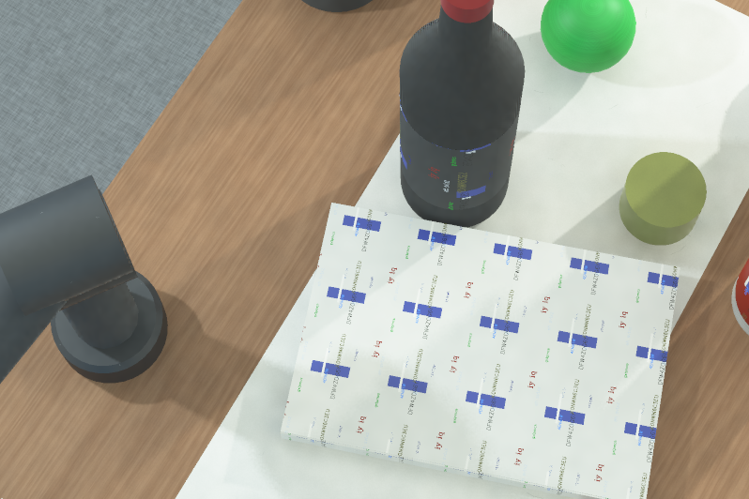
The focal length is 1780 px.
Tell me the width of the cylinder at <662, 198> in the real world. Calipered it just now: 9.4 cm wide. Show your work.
True size = 9.4 cm (your figure)
So the width is 9.4 cm.
